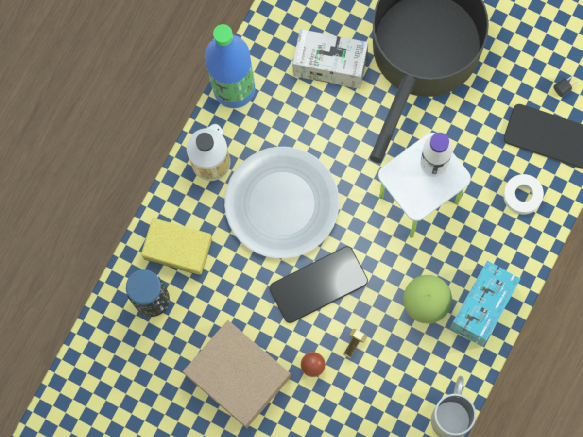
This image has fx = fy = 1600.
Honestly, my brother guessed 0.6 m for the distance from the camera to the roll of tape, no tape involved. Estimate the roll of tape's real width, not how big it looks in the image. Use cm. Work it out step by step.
Depth ~ 279.3 cm
Endpoints: (509, 180), (537, 208)
Apparent size = sqrt((537 - 509)**2 + (208 - 180)**2) = 40 px
Physical size = depth * apparent size / focal length = 279.3 * 40 / 1600 = 7.0 cm
